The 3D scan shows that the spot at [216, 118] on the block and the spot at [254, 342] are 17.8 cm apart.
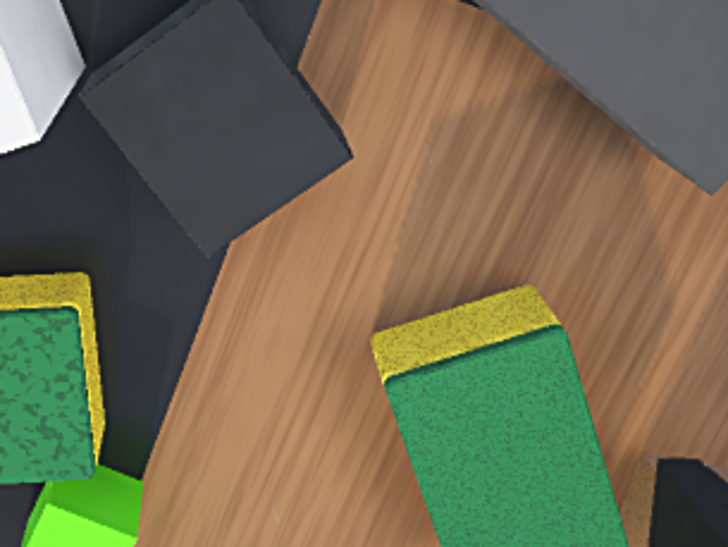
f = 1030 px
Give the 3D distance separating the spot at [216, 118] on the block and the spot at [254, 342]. 17.8 cm.
